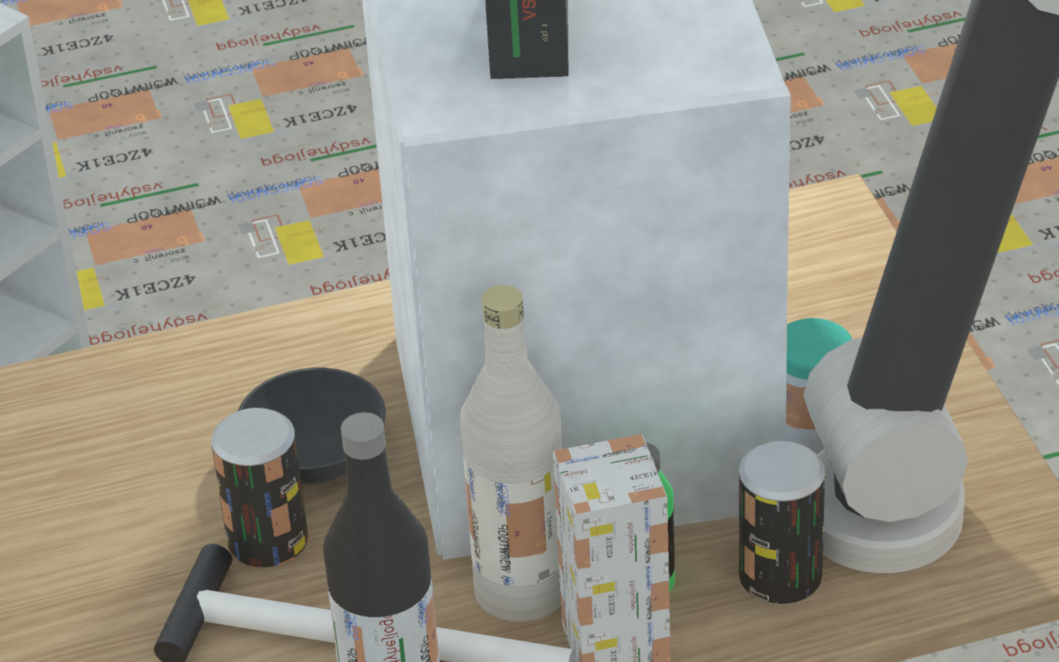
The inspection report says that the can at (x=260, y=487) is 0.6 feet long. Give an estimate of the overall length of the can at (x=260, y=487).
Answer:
0.6 feet.
